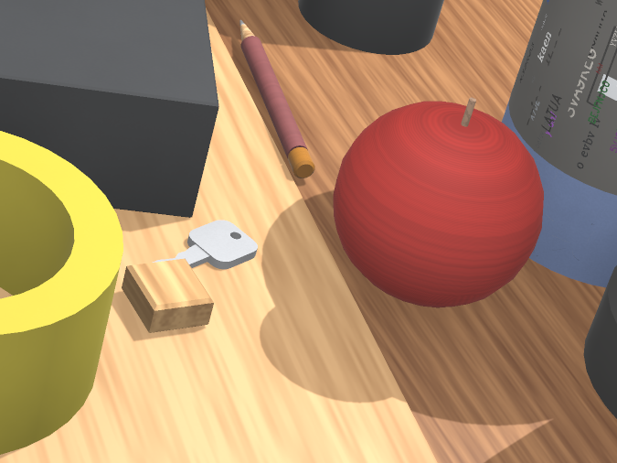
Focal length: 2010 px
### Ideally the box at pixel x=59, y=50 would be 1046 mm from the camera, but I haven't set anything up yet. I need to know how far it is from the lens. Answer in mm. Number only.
689

